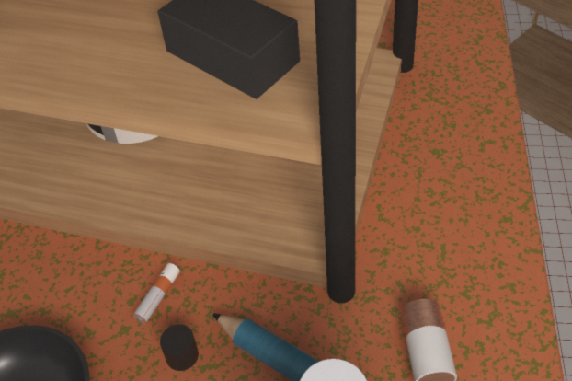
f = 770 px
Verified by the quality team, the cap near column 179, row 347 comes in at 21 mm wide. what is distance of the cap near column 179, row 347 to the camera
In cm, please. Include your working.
True span = 2.1 cm (given)
Endpoints: (163, 353), (195, 342)
Apparent span = √((195 − 163)² + (353 − 342)²) = 34 px
Distance = focal length × true span ÷ apparent span = 770 × 2.1 ÷ 34 = 47.6 cm
